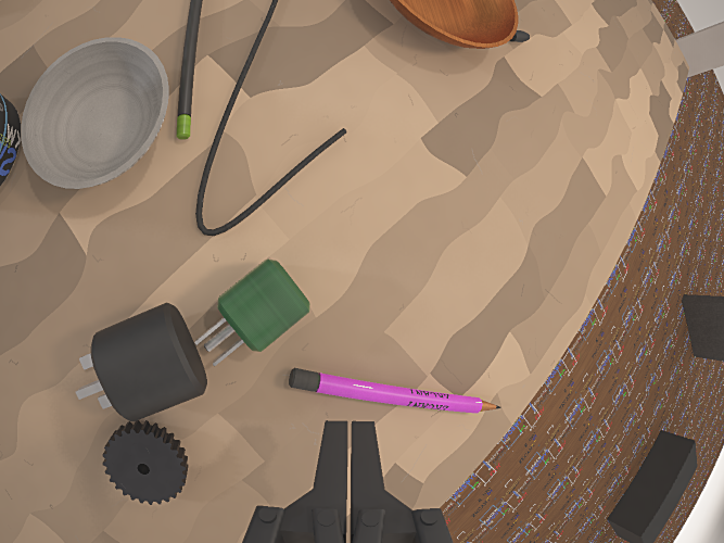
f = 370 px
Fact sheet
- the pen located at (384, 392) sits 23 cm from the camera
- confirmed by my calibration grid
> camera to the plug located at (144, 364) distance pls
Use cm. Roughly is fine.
approximately 15 cm
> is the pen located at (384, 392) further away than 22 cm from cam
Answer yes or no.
yes
